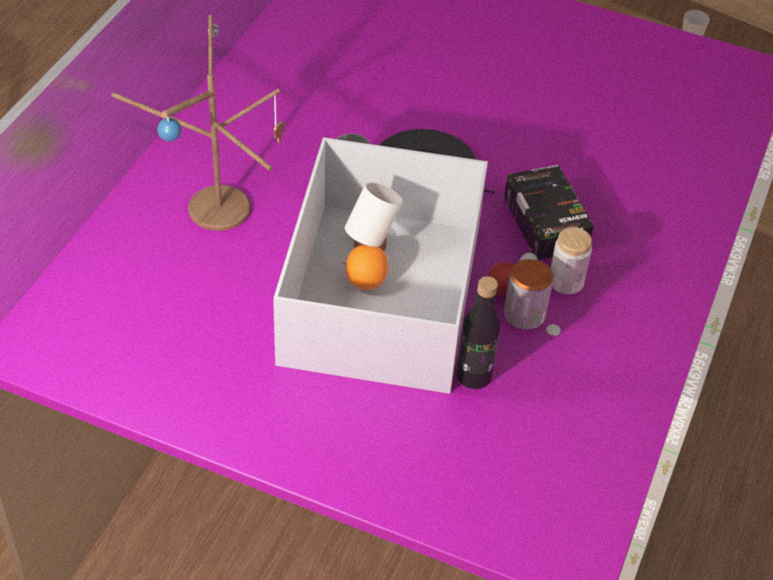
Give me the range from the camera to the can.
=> Its depth is about 226 cm.
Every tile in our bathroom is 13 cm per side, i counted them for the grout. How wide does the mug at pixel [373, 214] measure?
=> I'd put it at 7 cm.
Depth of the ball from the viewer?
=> I'd say 220 cm.
